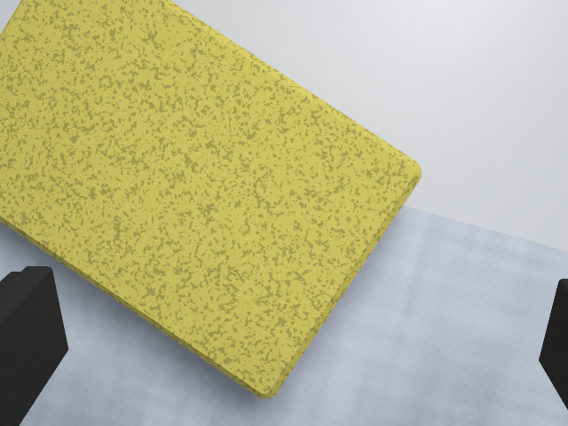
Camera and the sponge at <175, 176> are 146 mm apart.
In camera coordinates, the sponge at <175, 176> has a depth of 146 mm.
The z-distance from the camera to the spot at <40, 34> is 149 mm.
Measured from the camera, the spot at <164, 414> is 177 mm away.
